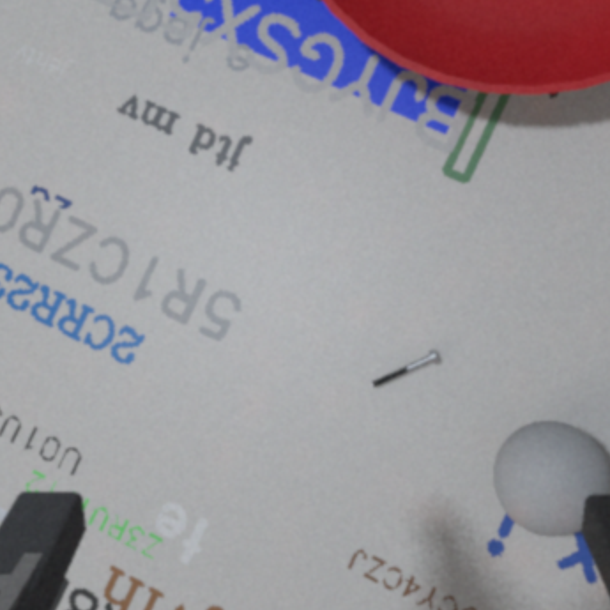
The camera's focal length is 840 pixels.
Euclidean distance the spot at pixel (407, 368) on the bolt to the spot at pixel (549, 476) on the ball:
6.9 centimeters.
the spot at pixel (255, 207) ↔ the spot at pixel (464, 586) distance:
16.6 centimeters.
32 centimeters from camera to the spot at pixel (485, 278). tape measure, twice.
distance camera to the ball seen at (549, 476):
27.4 centimeters.
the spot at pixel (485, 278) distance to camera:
32 centimeters.
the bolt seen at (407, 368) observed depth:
31.9 centimeters.
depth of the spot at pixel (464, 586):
31.5 centimeters.
